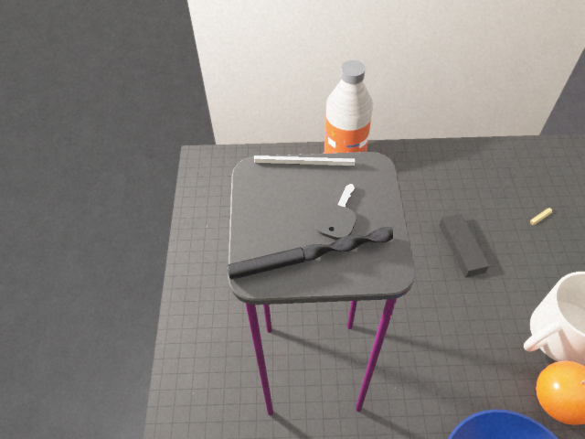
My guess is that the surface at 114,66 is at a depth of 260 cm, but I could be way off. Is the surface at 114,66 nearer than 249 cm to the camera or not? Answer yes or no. yes
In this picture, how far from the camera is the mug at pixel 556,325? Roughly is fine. The depth is 59 cm.
